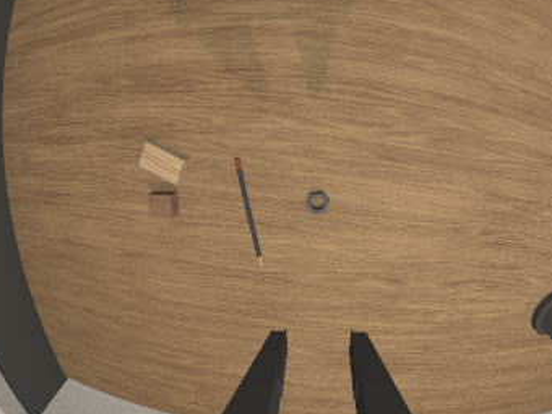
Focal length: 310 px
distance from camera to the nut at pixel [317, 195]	14 inches
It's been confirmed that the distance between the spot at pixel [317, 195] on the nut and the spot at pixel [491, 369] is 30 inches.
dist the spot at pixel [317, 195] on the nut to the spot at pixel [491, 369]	30 inches
